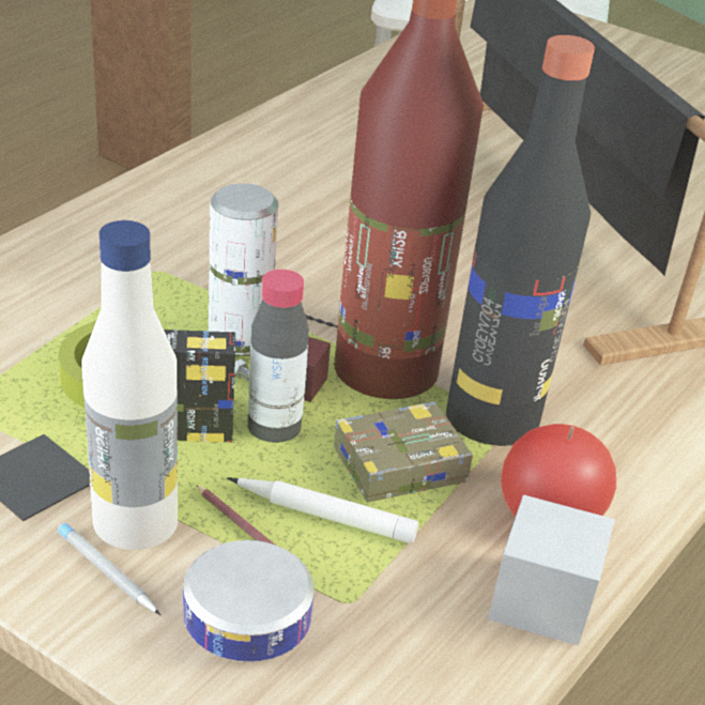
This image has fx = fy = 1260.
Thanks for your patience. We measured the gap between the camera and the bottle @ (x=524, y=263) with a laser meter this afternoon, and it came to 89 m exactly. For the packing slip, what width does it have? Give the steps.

89 m can't be right, so I'll go by the picture.
Distance from the camera ≈ 88.7 cm
Endpoints: (478, 229), (581, 250)
Size in the image = √((581 − 478)² + (250 − 229)²) = 105 px
True size = distance from the camera × size in the image / focal length = 88.7 × 105 / 1260 = 7.4 cm
